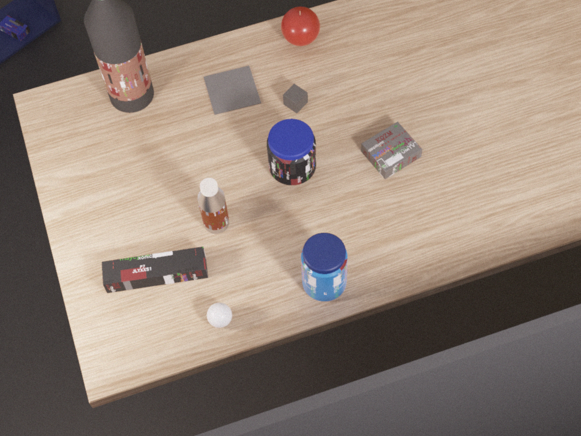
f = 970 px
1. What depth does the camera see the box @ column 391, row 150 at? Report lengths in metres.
1.8
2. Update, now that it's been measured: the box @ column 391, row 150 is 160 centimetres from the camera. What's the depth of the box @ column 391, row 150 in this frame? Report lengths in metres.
1.6
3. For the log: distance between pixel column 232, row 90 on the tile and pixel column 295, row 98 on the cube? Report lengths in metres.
0.12
